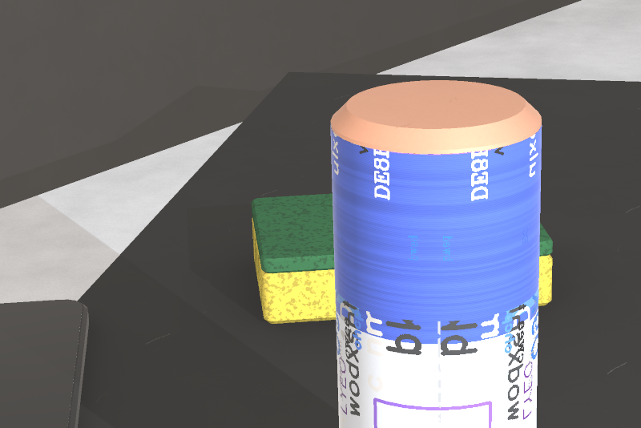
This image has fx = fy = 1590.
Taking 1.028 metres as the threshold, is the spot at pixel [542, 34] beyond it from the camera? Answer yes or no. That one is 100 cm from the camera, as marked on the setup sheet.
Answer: No.
